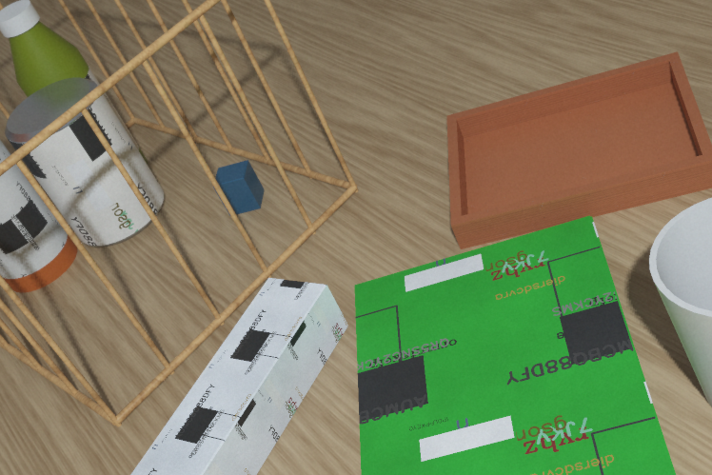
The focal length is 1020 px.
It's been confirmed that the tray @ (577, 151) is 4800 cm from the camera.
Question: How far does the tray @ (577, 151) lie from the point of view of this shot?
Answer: I think there's been a mix-up: it looks like 66 cm, not 4800 cm.

